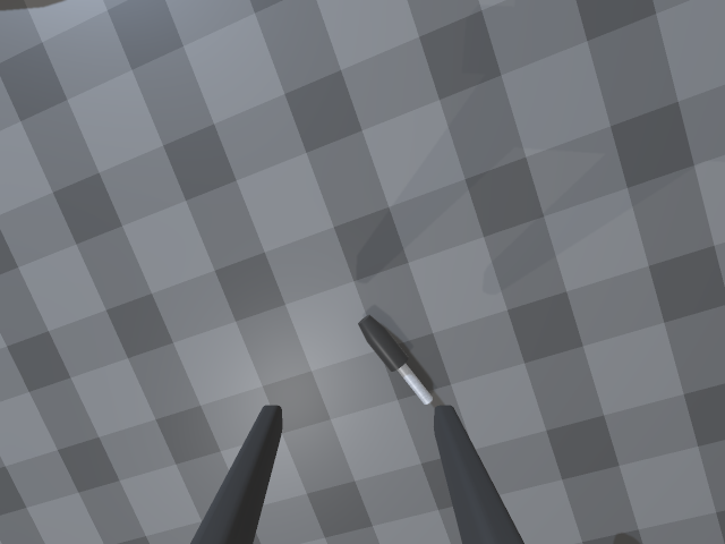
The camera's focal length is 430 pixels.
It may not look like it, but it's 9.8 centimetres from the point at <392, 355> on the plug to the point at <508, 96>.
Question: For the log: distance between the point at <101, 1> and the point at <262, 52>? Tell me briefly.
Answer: 6.1 centimetres

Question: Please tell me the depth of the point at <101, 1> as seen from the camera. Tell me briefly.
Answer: 15.3 centimetres.

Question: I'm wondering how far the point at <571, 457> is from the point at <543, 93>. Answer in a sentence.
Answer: It comes to 13.4 centimetres.

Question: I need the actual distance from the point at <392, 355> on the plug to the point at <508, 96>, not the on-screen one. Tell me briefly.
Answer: Using the given value, 9.8 centimetres.

